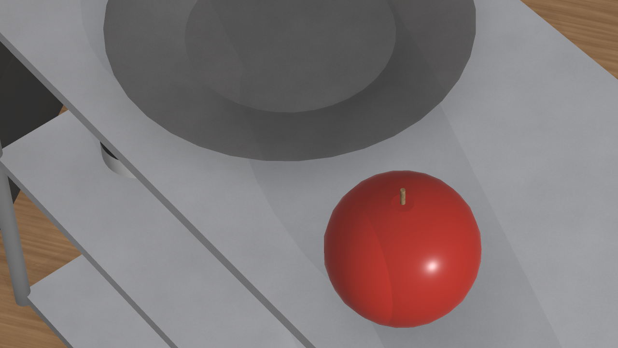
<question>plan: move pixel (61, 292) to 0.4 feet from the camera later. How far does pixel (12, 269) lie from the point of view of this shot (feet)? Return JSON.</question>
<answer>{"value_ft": 5}</answer>
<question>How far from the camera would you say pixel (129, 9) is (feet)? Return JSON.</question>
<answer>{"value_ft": 4.2}</answer>
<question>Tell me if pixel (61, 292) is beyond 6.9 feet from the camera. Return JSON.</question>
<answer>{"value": false}</answer>
